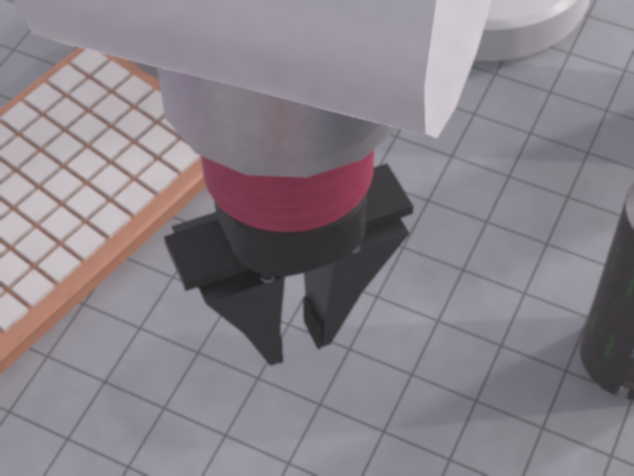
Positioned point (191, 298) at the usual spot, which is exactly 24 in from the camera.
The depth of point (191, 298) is 24 in.
